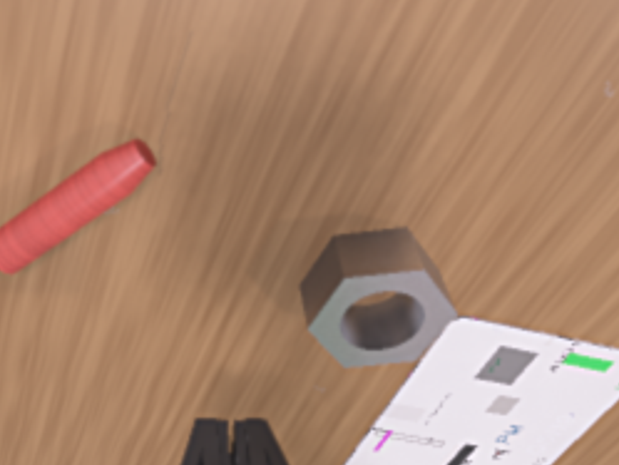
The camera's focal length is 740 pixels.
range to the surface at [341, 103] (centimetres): 13.5
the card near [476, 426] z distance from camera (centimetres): 20
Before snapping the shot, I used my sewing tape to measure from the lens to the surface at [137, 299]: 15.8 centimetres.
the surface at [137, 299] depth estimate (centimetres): 15.8
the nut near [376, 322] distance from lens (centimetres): 16.4
